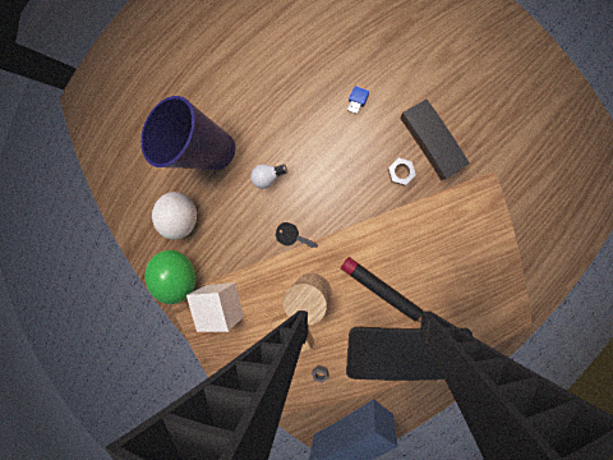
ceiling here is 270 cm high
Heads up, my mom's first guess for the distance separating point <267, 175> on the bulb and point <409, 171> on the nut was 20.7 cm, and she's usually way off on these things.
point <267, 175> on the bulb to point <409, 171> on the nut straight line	15 cm
